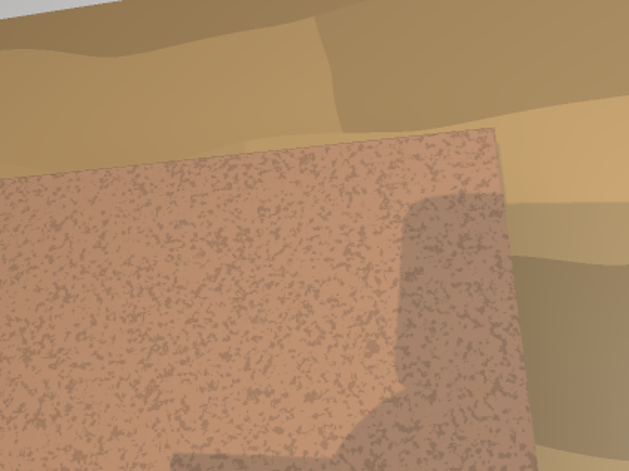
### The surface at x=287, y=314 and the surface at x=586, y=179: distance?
4.2 in

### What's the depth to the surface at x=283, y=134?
9.5 in

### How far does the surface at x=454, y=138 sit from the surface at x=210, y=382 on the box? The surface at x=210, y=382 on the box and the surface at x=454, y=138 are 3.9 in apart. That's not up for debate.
3.9 in

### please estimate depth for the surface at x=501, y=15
10 in

